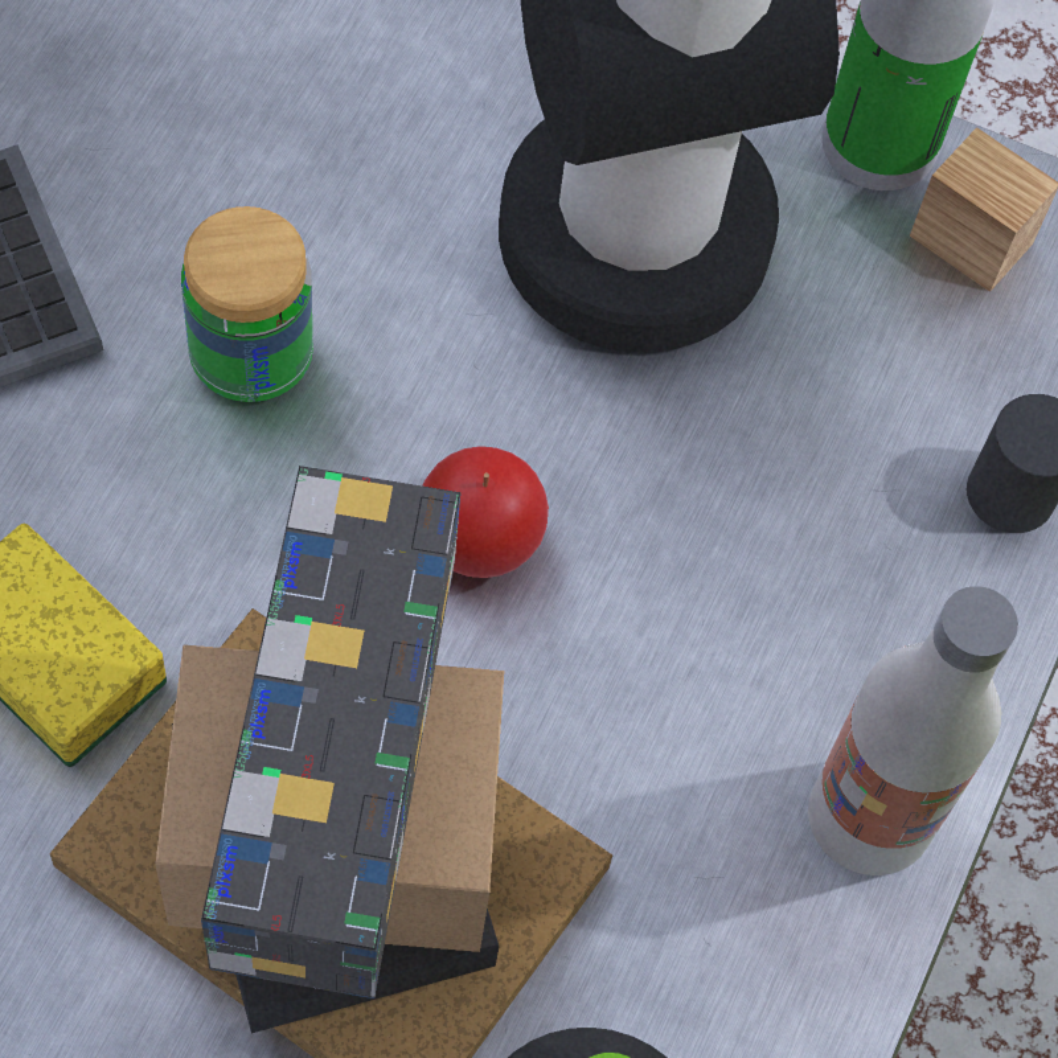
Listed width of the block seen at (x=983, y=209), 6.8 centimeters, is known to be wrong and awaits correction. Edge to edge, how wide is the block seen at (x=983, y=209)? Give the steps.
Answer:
Depth ≈ 130.7 cm
Edges: (932, 174), (1032, 242)
Apparent span = sqrt((1032 - 932)^2 + (242 - 174)^2) = 121 px
Focal length ≈ 2550 px
Actual span = depth * apparent span / focal length = 130.7 * 121 / 2550 = 6.2 cm
